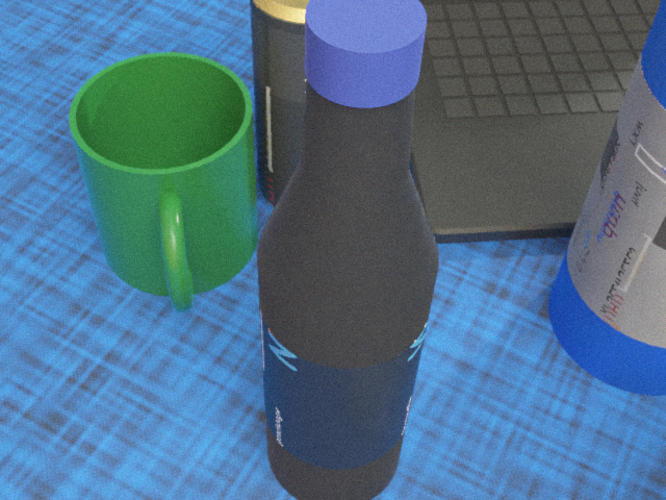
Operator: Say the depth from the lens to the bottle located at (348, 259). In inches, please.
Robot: 10 inches.
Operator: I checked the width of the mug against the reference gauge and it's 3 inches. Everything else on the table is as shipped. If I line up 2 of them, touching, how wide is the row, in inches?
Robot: 6 inches.
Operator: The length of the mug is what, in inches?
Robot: 5 inches.
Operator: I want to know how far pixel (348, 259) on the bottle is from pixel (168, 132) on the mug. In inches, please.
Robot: 9 inches.
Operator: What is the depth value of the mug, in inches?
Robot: 18 inches.
